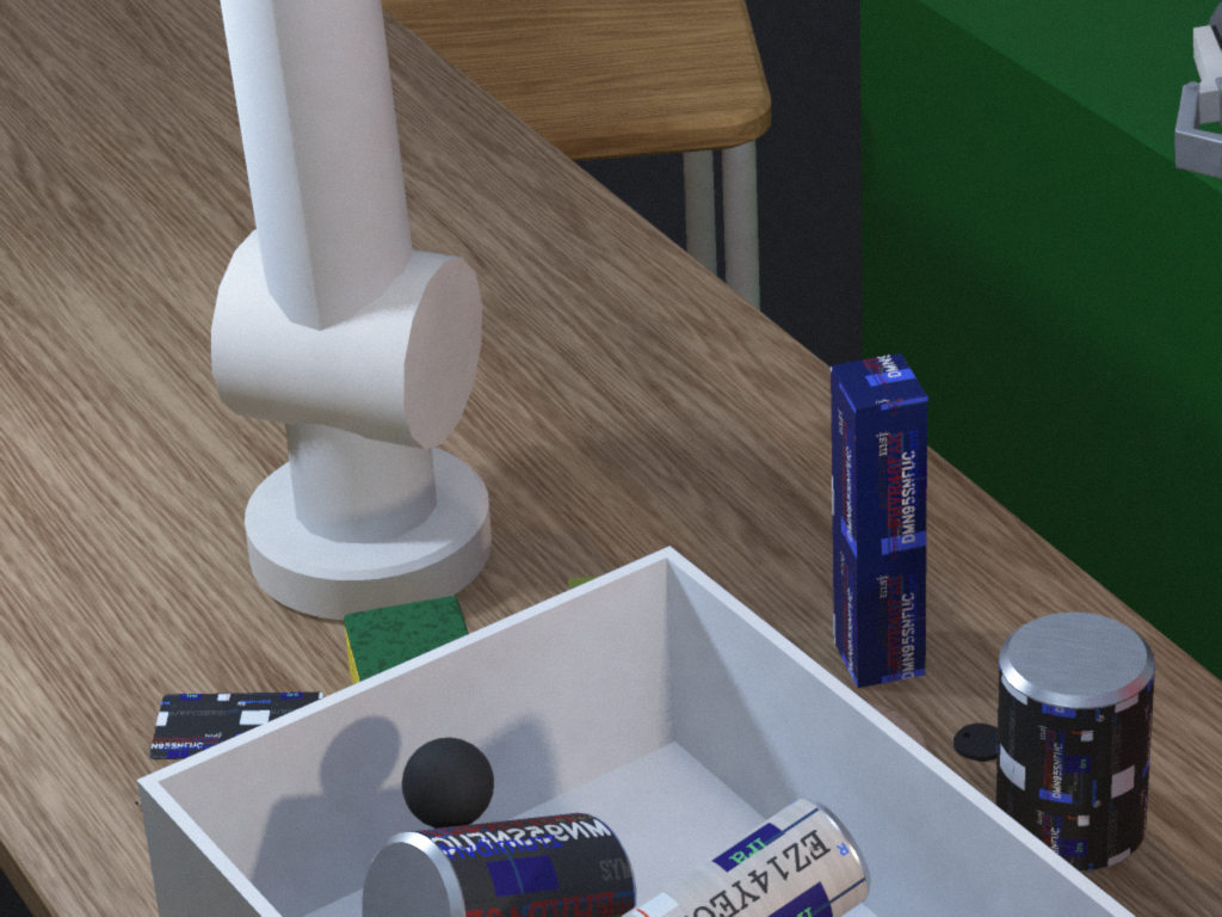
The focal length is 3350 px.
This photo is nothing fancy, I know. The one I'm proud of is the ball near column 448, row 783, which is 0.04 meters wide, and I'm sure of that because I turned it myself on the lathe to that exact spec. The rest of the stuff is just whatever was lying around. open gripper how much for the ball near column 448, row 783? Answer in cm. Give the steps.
Real size = 4.0 cm (from the question)
So the width is 4.0 cm.
